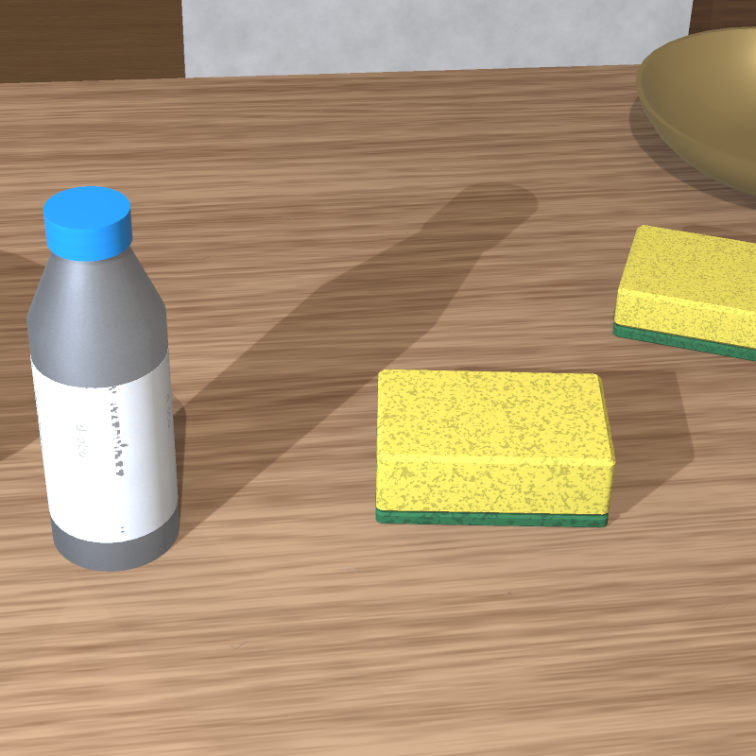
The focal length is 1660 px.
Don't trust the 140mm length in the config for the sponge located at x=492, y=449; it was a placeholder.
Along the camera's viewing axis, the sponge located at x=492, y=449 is 666mm out.
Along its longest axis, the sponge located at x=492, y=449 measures 95mm.
